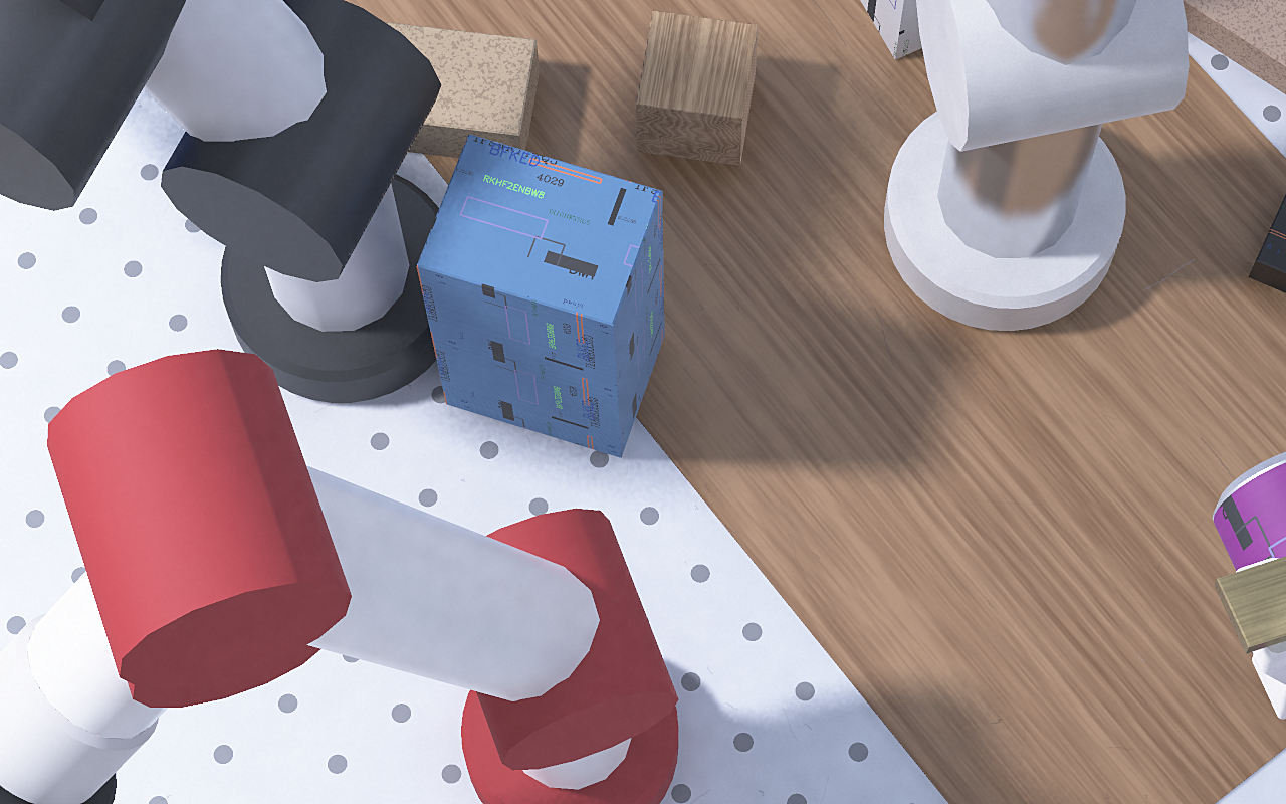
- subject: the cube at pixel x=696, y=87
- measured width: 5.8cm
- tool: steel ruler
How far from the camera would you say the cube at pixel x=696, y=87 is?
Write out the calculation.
Actual size = 5.8 cm (your figure)
Opposite edges: (640, 80), (750, 95)
Size in the image = √((750 - 640)² + (95 - 80)²) = 111 px
Focal length ≈ 2840 px
Distance from the camera = focal length × actual size / size in the image = 2840 × 5.8 / 111 = 148.4 cm
